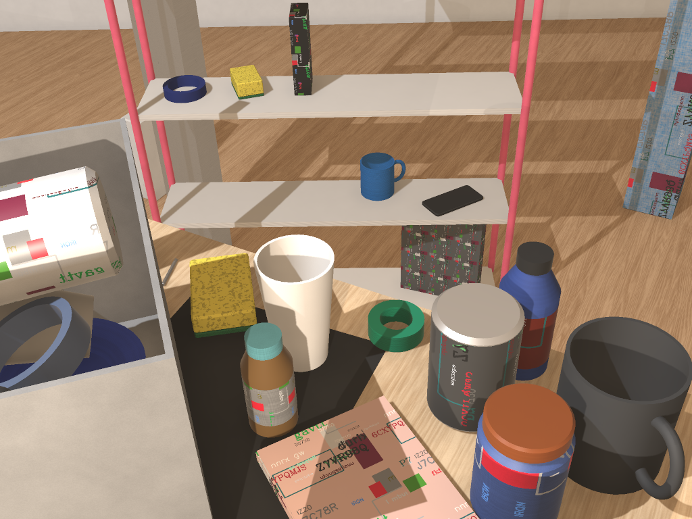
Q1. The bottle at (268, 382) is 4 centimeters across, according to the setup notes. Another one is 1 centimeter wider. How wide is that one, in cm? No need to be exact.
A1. 5 centimeters

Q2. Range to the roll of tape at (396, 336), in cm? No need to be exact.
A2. 69 centimeters

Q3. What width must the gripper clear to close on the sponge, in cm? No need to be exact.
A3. 6 centimeters

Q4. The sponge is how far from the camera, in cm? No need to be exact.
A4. 73 centimeters

